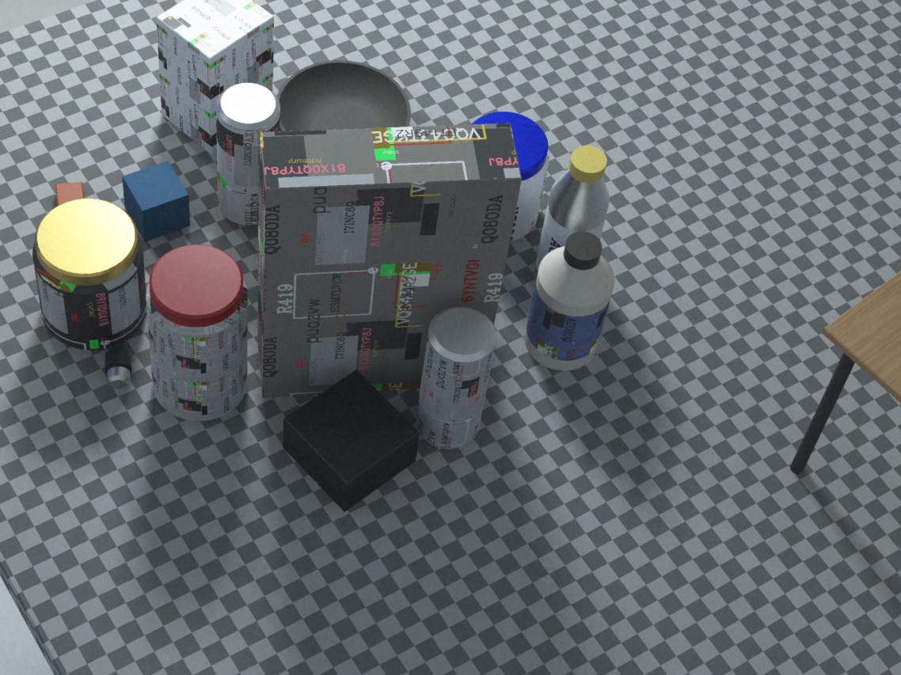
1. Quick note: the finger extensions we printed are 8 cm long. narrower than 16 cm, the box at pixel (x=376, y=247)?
No
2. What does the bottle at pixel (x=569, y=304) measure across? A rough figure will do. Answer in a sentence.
The bottle at pixel (x=569, y=304) measures 6 cm across.
